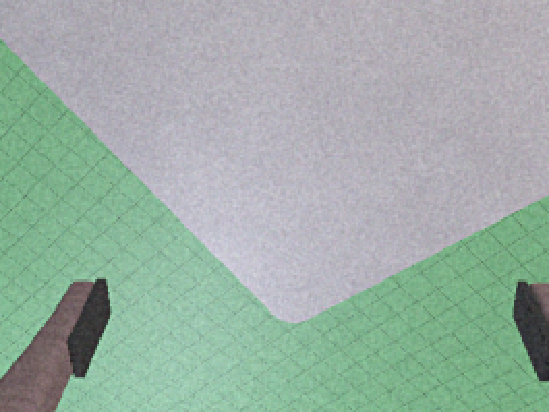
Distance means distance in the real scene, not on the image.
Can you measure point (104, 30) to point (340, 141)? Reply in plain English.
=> Taking depth into account, point (104, 30) and point (340, 141) are 6 inches apart.
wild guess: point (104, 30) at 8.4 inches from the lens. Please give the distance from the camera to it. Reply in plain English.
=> The range from the camera to point (104, 30) is 17.1 inches.
